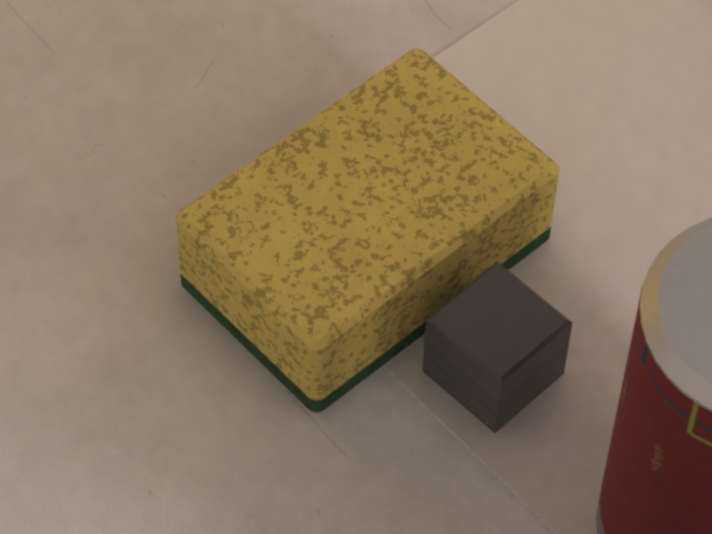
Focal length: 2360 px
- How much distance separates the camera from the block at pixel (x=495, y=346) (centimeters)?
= 70
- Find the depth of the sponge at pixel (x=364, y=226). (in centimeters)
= 71.6
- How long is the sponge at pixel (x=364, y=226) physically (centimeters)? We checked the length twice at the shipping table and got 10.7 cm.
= 10.7
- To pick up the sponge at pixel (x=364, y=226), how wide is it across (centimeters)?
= 7
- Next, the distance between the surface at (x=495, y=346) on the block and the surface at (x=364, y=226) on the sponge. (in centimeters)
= 5.4
